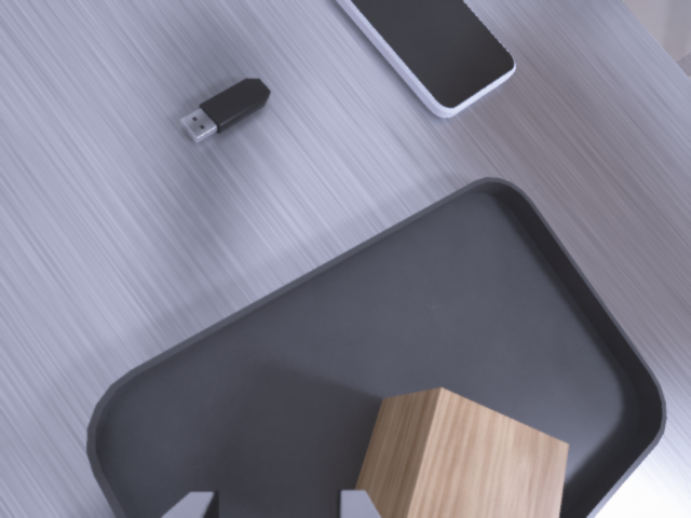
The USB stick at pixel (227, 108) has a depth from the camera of 9.2 inches.
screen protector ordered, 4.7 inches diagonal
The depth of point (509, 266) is 10.3 inches.
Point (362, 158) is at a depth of 10.2 inches.
